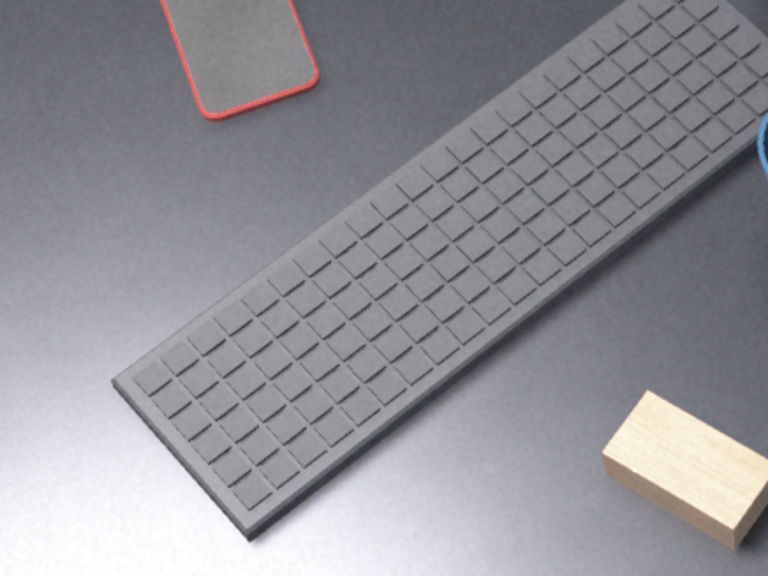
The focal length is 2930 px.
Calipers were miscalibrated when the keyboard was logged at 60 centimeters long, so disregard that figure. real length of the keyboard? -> 43 centimeters.
